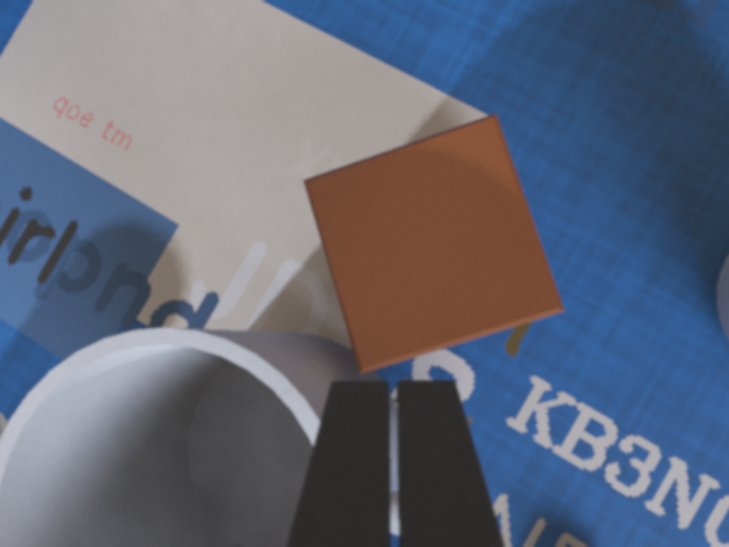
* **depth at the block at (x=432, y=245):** 140 millimetres
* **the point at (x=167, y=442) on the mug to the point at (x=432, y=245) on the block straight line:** 96 millimetres
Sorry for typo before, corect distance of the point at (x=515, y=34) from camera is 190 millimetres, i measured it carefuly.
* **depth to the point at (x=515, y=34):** 190 millimetres
